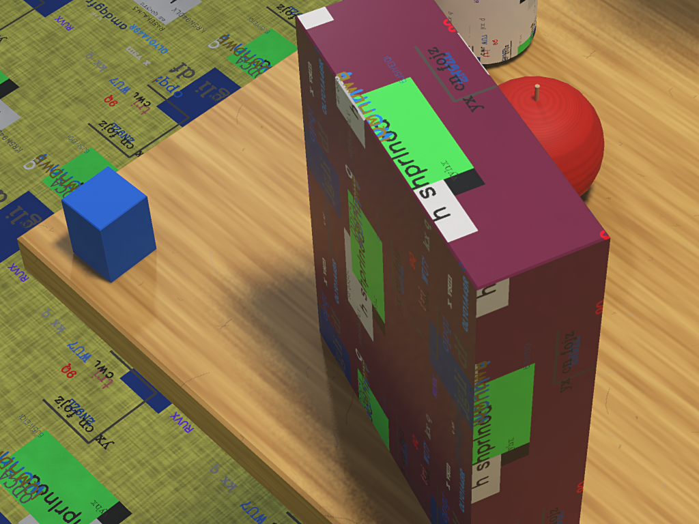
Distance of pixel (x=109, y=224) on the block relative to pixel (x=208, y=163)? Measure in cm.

10.1 centimeters

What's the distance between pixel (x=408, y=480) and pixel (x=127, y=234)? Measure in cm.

20.3 centimeters

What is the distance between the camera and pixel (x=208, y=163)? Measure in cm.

105.8 centimeters

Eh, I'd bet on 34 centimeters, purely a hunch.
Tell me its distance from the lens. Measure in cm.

105.8 centimeters

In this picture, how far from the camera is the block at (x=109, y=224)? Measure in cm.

97.5 centimeters

